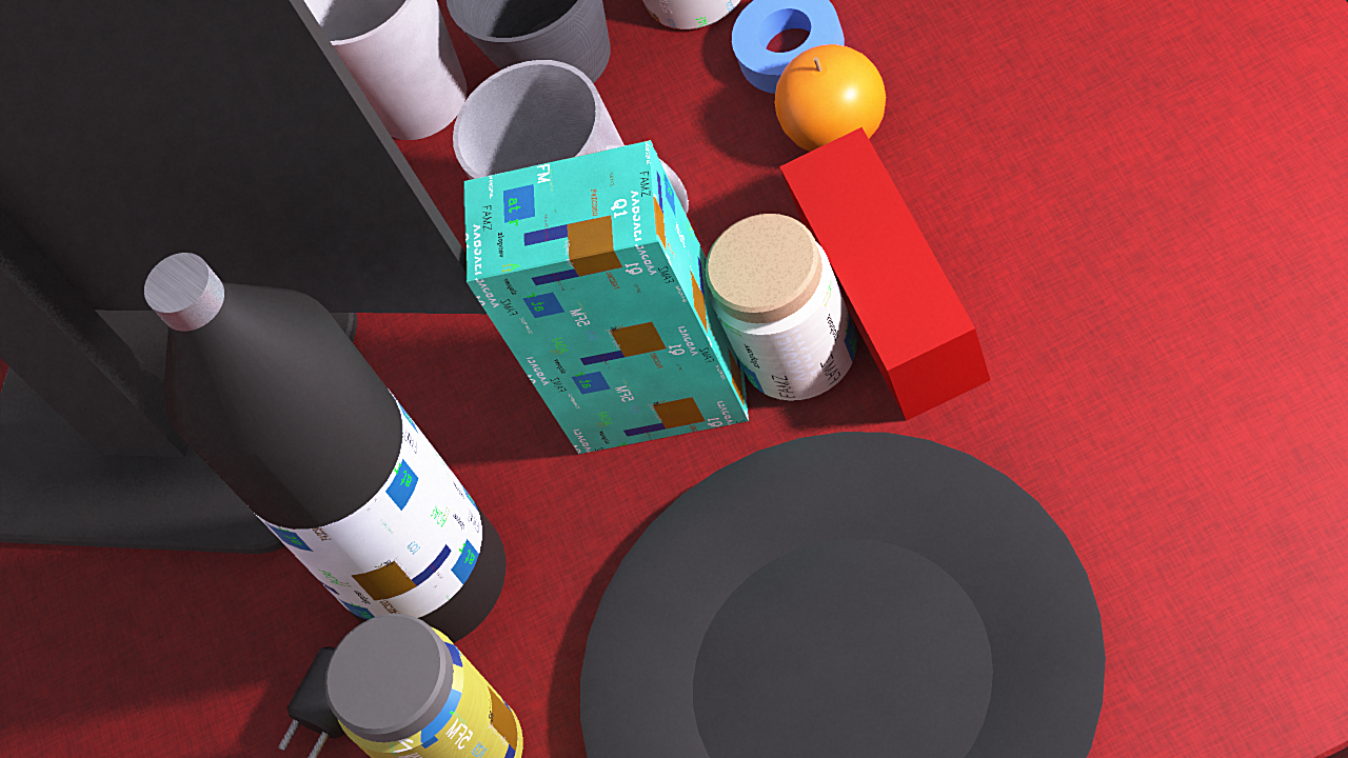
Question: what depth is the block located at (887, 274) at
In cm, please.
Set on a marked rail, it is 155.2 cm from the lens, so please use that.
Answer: 155.2 cm

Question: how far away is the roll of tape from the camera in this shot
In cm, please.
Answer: approx. 175.7 cm

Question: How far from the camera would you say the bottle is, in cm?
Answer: approx. 135.6 cm

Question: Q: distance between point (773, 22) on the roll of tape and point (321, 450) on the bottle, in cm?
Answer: approx. 58.5 cm

